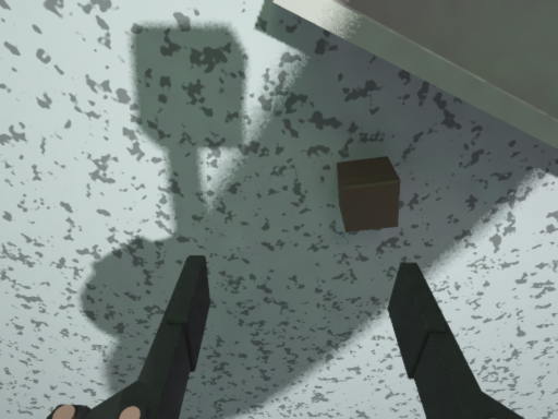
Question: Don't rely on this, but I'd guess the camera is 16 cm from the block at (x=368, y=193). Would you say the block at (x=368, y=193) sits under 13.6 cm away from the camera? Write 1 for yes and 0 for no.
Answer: 0

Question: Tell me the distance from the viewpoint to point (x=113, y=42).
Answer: Point (x=113, y=42) is at a depth of 16.5 cm.

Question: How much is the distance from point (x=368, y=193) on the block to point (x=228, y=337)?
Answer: The direct distance between point (x=368, y=193) on the block and point (x=228, y=337) works out to 17.2 cm.

